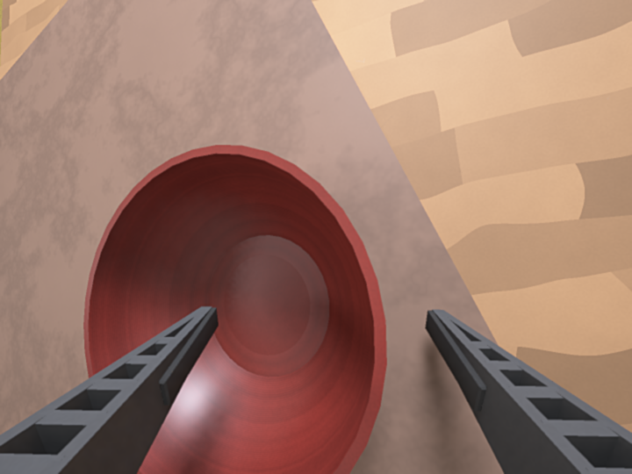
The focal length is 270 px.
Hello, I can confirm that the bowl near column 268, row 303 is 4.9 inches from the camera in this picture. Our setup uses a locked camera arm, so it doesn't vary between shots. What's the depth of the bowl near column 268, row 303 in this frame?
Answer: Using the given value, 4.9 inches.
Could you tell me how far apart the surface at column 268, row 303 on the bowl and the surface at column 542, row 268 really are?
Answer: Straight line: 4.3 inches.
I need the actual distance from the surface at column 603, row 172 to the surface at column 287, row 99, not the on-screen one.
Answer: I get 5 inches.
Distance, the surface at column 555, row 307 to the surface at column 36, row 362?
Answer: I get 12.1 inches.
